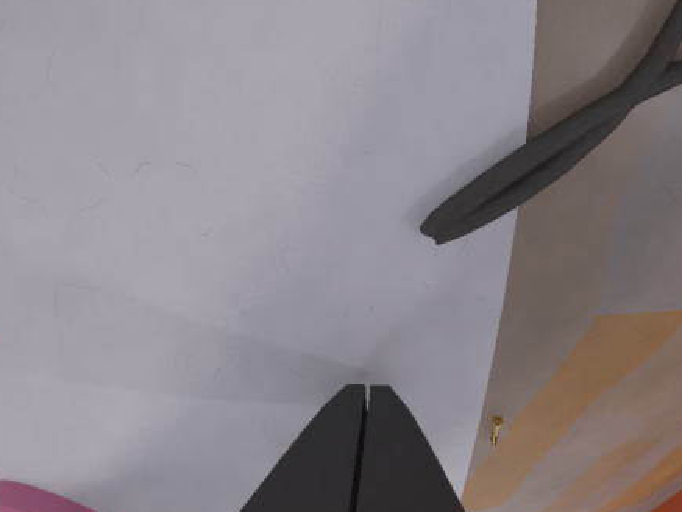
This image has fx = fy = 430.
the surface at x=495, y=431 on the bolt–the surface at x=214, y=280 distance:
5 inches
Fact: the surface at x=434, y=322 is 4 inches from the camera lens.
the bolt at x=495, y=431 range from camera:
5 inches
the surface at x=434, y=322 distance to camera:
4 inches
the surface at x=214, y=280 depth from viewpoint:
3 inches
